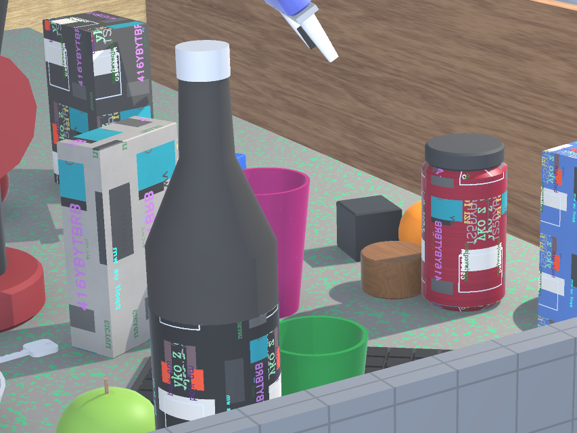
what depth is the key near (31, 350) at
1.226 metres.
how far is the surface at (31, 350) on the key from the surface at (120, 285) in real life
0.09 metres.
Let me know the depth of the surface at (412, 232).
1.368 metres.
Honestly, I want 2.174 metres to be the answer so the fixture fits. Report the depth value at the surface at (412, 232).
1.368 metres.
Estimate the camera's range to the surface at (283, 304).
1.283 metres.
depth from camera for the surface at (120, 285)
1.209 metres.
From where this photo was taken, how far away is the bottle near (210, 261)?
0.867 metres.
